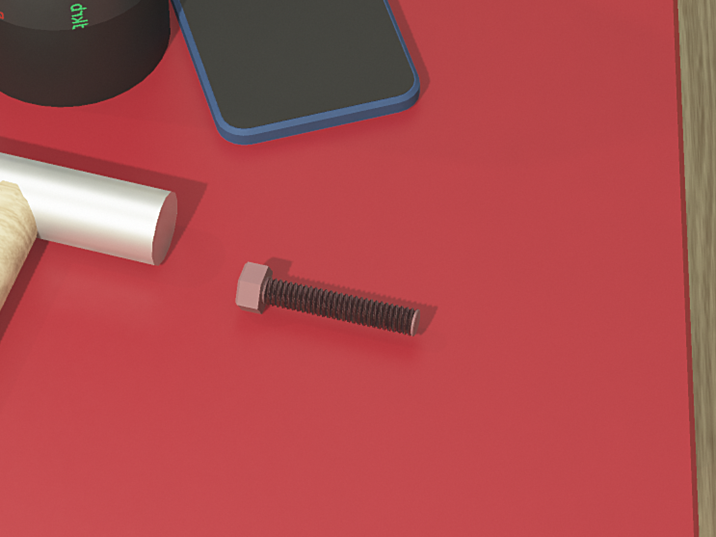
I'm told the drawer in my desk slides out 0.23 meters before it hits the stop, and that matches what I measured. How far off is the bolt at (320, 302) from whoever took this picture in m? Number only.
1.45
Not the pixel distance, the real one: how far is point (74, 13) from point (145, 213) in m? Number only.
0.08
